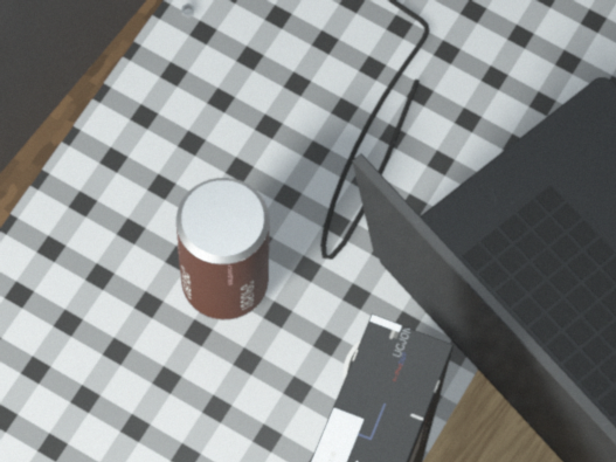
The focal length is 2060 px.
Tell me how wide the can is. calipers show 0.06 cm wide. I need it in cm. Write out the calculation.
0.06 cm can't be right, so I'll go by the picture.
Distance ≈ 146.0 cm
Edge pixels: (178, 249), (268, 249)
Apparent size = 268 - 178 = 90 px
True size = distance × apparent size / focal length = 146.0 × 90 / 2060 = 6.4 cm
